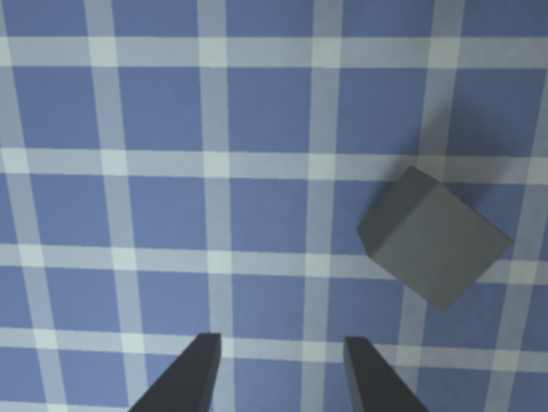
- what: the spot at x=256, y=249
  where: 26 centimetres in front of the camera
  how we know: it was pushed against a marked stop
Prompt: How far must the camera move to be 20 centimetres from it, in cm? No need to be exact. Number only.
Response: 6

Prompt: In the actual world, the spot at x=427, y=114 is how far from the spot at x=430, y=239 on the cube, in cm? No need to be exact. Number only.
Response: 8

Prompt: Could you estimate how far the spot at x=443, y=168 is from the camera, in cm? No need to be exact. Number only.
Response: 24

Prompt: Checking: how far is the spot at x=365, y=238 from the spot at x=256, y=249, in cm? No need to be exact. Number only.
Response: 8

